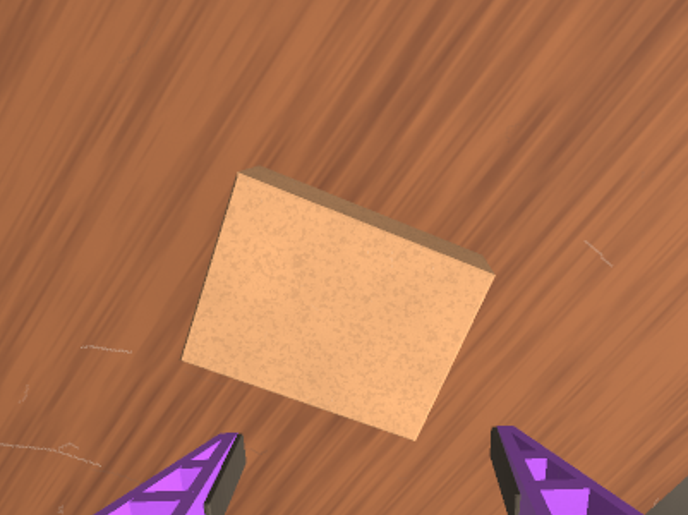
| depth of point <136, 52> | 17 centimetres |
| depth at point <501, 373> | 18.5 centimetres |
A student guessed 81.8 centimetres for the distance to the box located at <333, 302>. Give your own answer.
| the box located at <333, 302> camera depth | 15.6 centimetres |
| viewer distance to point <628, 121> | 15.7 centimetres |
